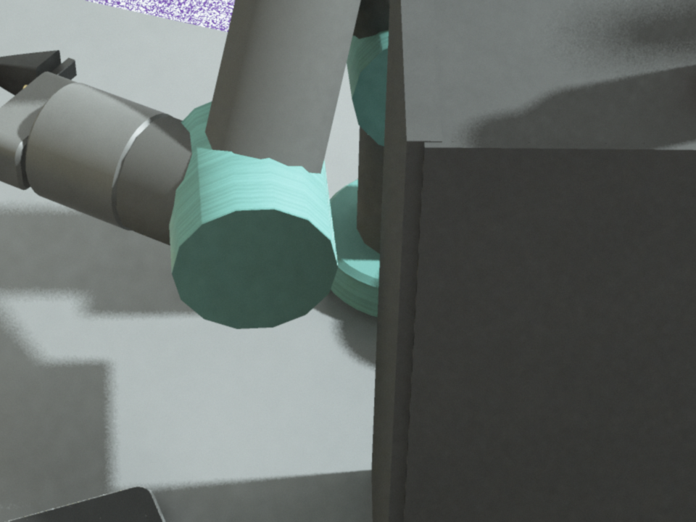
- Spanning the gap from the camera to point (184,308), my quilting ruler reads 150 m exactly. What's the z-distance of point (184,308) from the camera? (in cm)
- 150 m can't be right. It looks like about 153.2 centimetres.
